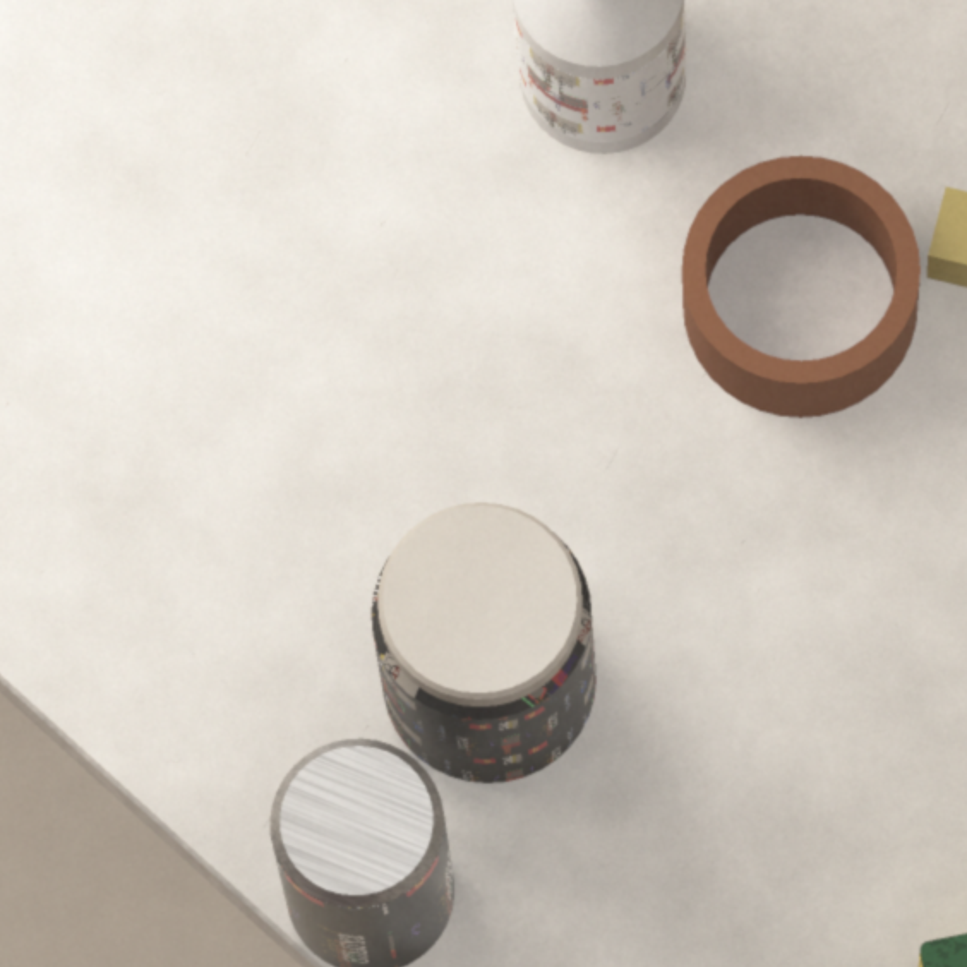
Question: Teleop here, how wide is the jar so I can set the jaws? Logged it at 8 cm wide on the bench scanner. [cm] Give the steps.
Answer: Physical span ~ 8.0 cm (your figure)
So the width is 8.0 cm.
